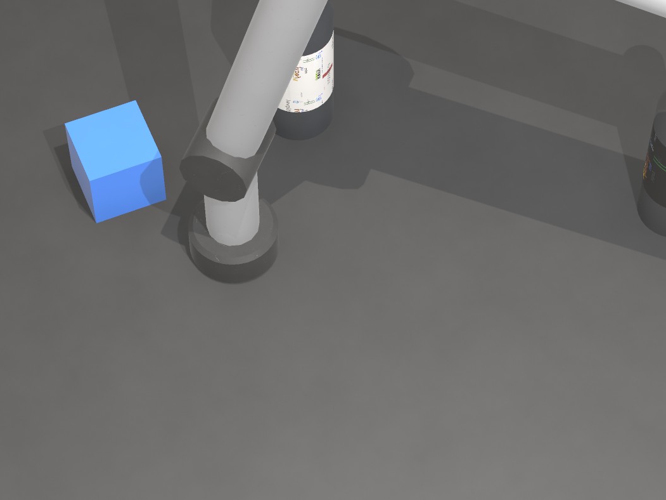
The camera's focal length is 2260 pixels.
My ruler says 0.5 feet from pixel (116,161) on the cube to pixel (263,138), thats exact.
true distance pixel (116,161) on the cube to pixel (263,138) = 0.5 feet
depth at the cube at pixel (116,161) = 5.8 feet
